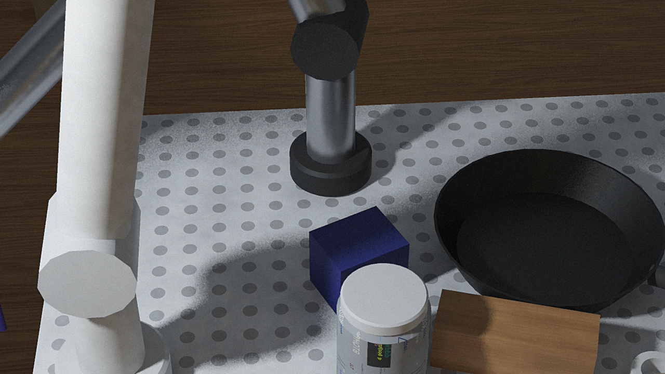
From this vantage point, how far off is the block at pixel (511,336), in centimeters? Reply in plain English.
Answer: 108.8 cm, roughly.
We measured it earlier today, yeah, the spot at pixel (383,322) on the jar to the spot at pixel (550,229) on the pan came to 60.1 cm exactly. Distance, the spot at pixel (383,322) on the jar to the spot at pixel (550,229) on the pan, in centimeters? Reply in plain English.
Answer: Using the given value, 60.1 cm.
